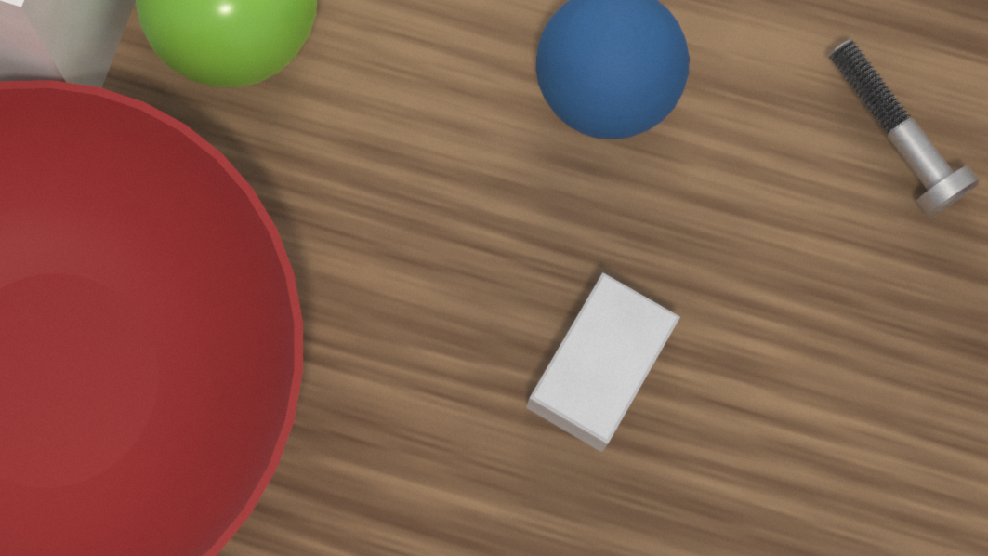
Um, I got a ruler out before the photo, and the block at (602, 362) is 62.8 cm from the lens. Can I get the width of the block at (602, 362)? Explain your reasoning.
Depth = 62.8 cm (your figure)
Edges: (563, 340), (640, 384)
Span in the image = √((640 - 563)² + (384 - 340)²) = 89 px
Focal length ≈ 1800 px
Actual span = depth × span in the image / focal length = 62.8 × 89 / 1800 = 3.1 cm
